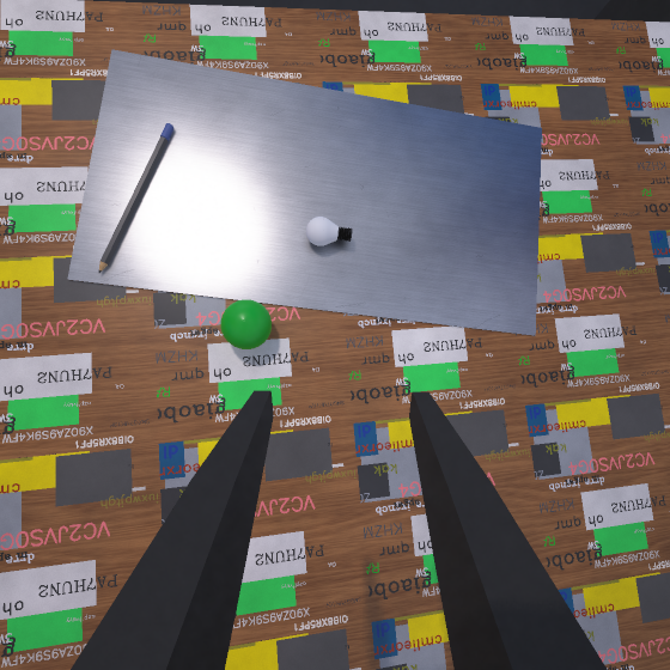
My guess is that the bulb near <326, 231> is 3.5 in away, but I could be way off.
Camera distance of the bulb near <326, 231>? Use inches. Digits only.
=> 12.9
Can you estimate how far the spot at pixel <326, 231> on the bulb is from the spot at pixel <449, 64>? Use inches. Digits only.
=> 8.9
